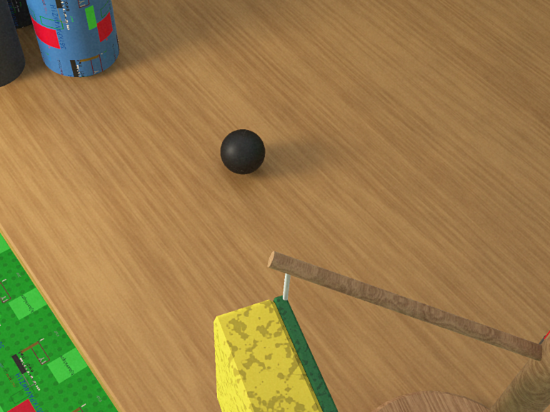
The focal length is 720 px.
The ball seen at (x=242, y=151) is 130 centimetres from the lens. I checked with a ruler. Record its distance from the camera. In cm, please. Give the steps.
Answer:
Distance ≈ 130.0 cm, as given
There's nothing to calculate: the depth is 130.0 cm.
